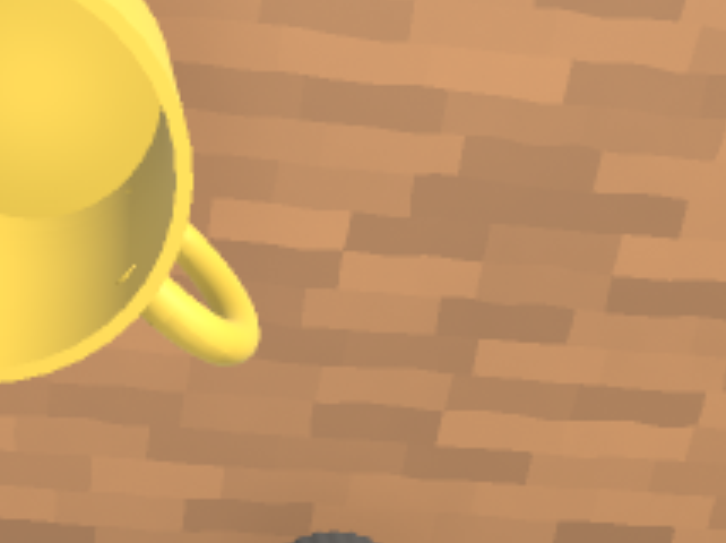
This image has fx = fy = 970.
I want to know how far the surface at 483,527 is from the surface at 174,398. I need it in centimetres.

11.4 cm

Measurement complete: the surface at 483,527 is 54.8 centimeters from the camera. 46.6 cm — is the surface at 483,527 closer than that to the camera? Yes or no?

no

